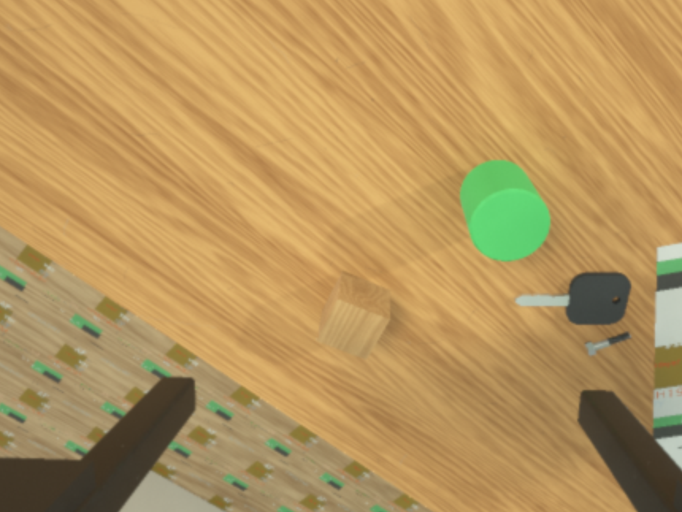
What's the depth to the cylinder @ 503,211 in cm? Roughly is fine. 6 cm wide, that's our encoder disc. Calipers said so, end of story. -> 20 cm
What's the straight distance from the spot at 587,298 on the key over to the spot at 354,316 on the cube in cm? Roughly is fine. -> 11 cm
